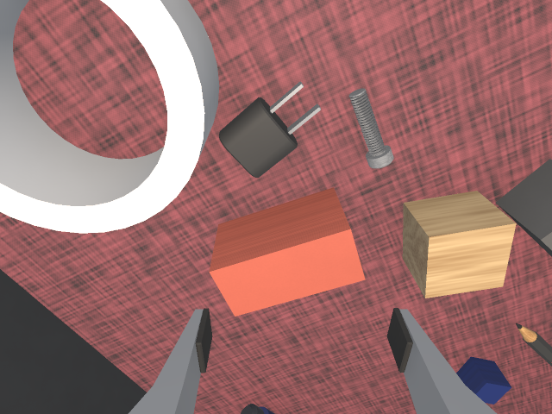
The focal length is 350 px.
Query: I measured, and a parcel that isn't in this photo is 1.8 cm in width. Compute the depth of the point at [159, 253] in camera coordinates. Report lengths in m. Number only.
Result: 0.203
